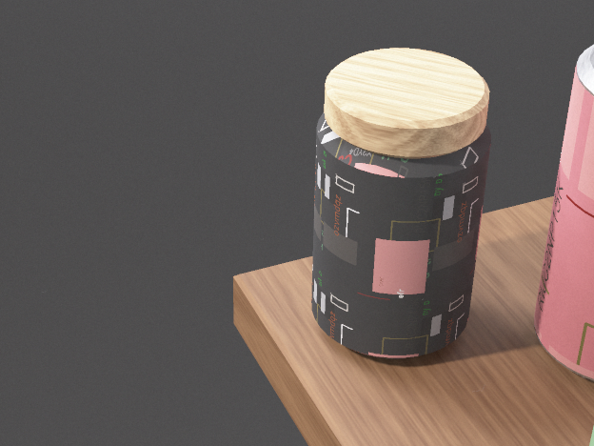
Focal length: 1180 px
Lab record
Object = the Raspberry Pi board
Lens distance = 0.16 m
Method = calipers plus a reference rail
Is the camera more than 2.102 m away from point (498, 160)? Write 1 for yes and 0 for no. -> 0
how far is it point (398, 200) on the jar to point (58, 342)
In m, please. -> 1.099 m
